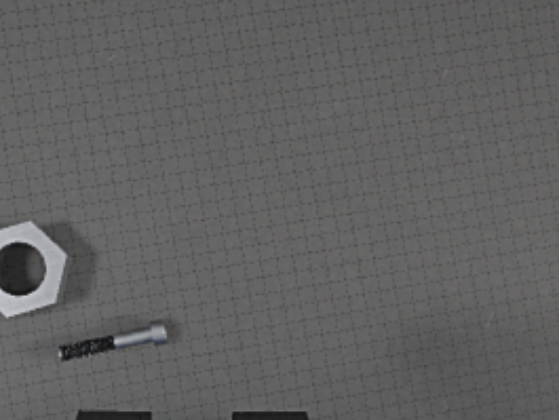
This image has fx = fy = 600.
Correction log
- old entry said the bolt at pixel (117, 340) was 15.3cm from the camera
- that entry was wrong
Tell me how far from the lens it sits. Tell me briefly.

About 26.9cm from the camera.

